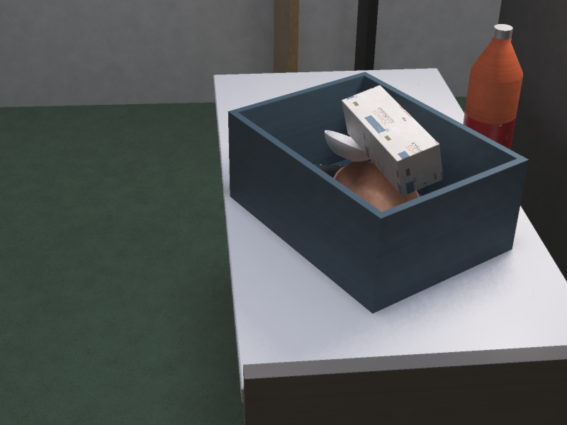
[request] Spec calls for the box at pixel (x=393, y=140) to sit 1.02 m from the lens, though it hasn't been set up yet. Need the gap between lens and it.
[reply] 1.4 m
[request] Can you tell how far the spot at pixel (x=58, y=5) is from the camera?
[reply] 3.56 m
